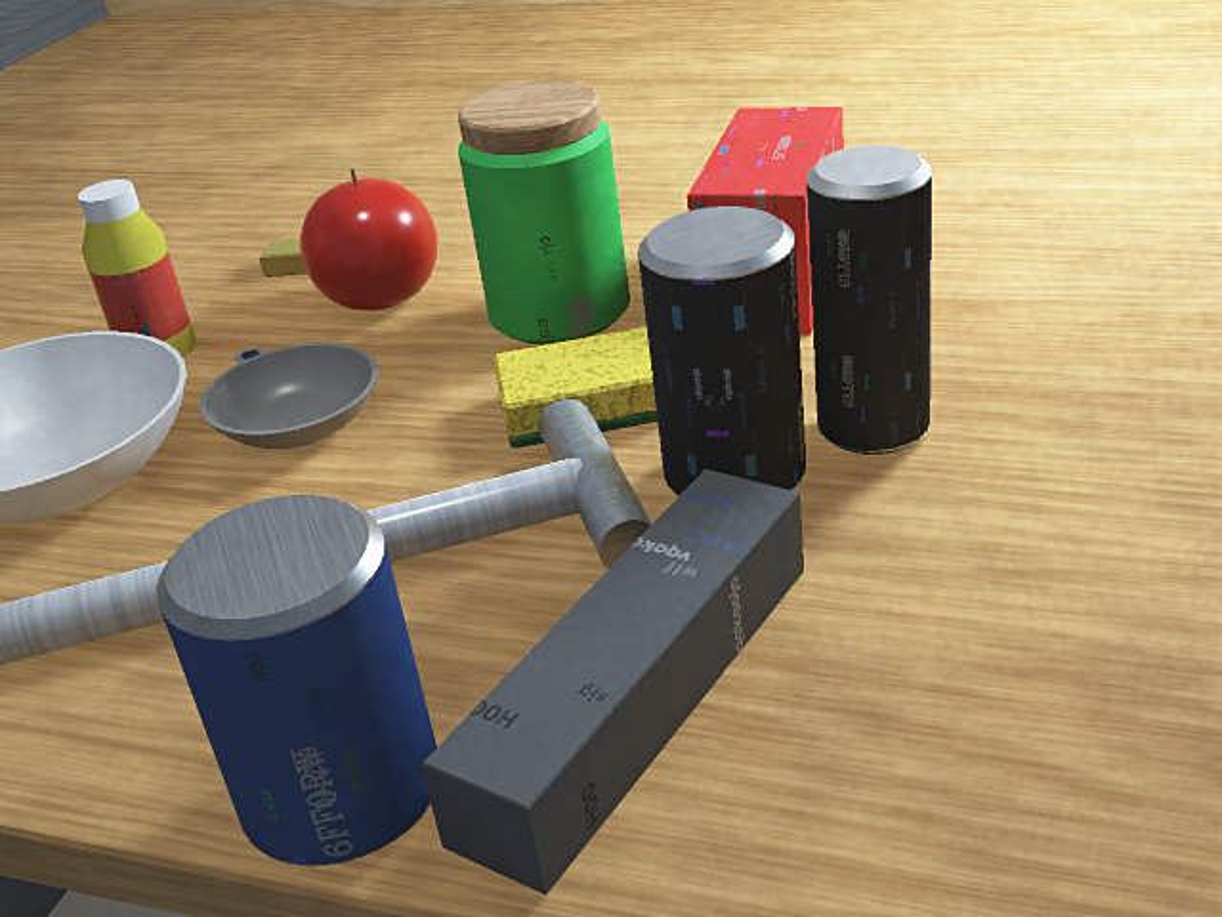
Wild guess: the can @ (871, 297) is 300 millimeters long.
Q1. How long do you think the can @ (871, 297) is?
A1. 139 millimeters.

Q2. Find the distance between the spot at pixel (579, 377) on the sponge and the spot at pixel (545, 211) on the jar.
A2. 98 millimeters.

